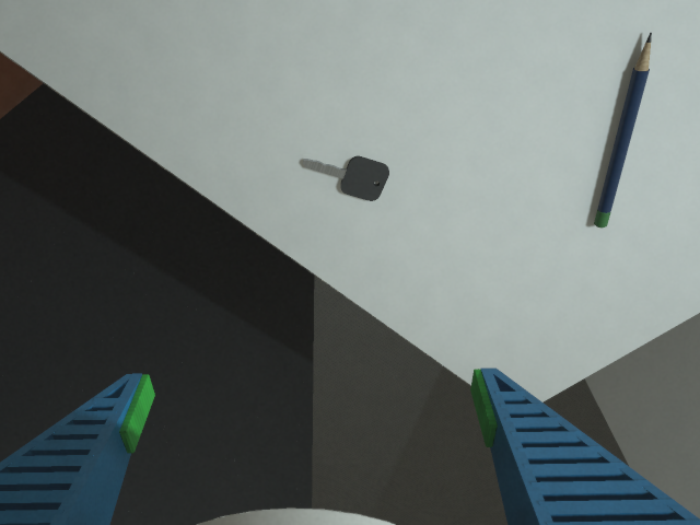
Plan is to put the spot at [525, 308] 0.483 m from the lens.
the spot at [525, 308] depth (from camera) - 0.424 m.
